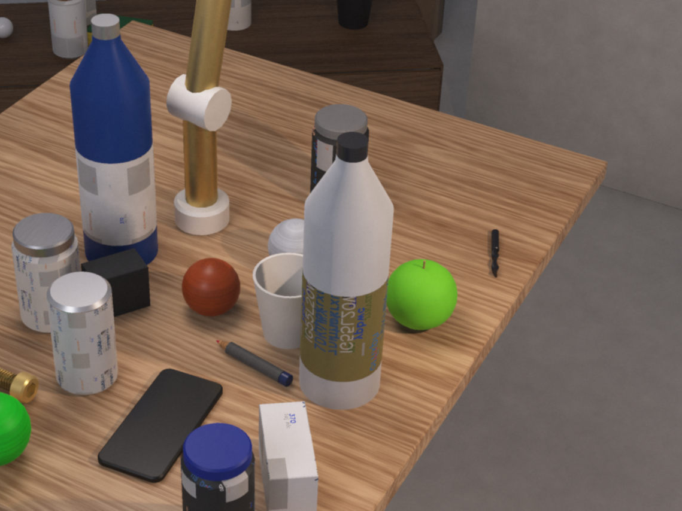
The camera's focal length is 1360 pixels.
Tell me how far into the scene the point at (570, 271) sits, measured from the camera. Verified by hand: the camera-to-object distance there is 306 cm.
306 cm

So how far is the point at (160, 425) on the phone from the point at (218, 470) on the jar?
21 cm

